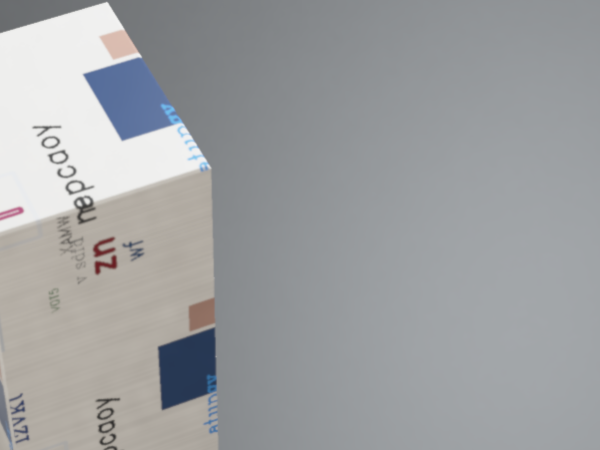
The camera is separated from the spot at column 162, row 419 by 58.2 cm.
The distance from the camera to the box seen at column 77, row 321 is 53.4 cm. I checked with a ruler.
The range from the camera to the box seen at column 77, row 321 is 53.4 cm.
